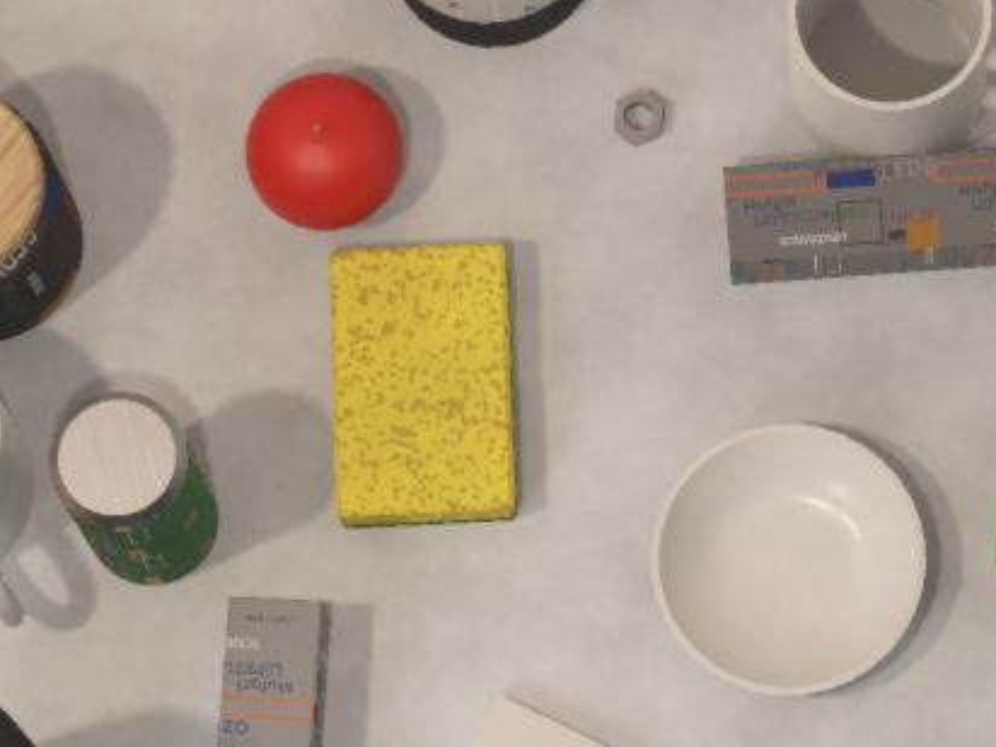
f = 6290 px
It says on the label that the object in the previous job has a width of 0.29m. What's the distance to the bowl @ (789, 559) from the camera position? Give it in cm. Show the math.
Real size: about 10.8 cm
Edges: (663, 609), (915, 508)
Size in the image = sqrt((915 - 663)^2 + (609 - 508)^2) = 271 px
Depth = focal length * real size / size in the image = 6290 * 10.8 / 271 = 250.7 cm
